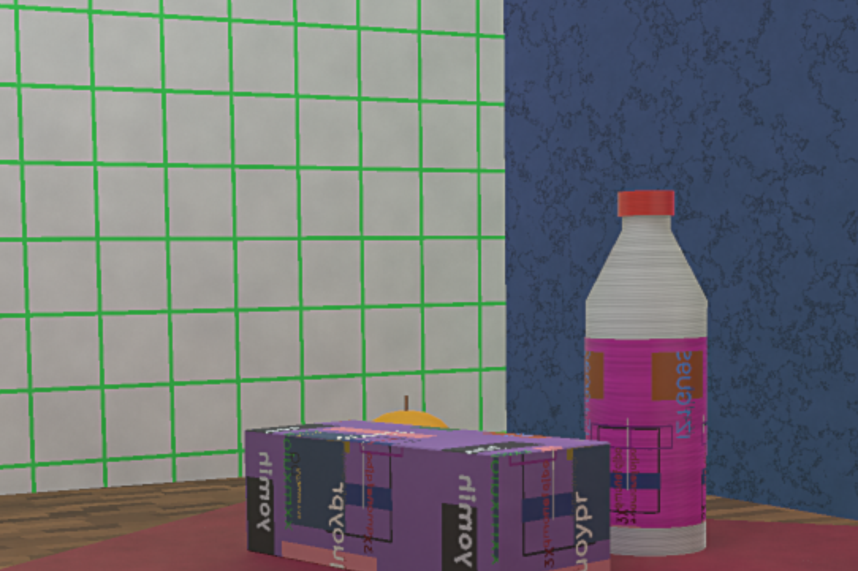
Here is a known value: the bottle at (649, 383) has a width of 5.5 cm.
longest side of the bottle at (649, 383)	16.7 cm
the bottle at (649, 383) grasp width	5.5 cm
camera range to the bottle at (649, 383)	74.1 cm
